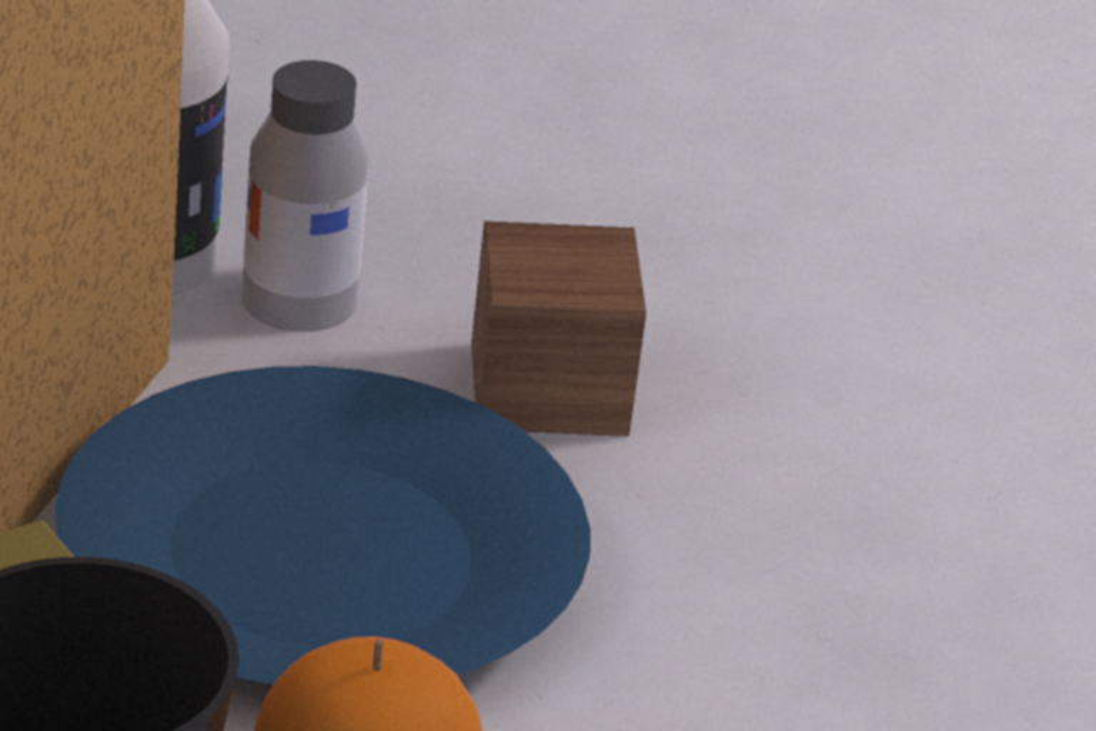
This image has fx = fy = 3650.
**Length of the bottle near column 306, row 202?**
0.1 metres

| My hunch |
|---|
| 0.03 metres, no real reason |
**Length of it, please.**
0.1 metres

